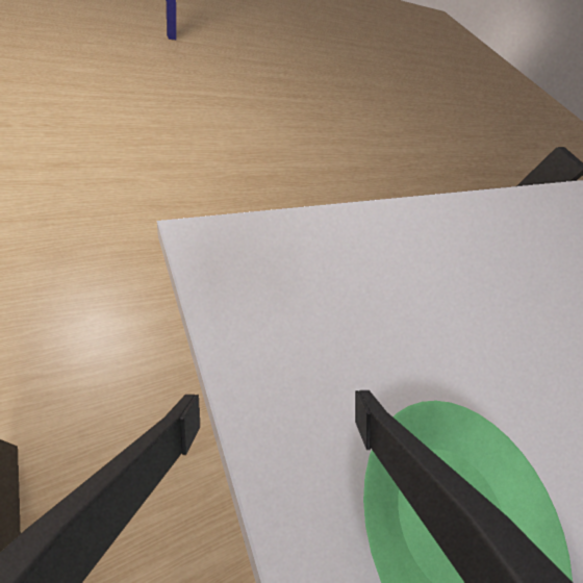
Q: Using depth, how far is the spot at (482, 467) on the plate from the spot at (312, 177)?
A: 1.58 m.
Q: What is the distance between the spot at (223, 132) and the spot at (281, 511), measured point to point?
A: 1.778 m.
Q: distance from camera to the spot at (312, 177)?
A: 1.687 m.
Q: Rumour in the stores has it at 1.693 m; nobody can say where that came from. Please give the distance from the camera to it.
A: 1.687 m.
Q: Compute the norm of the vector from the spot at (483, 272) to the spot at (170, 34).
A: 2.446 m.
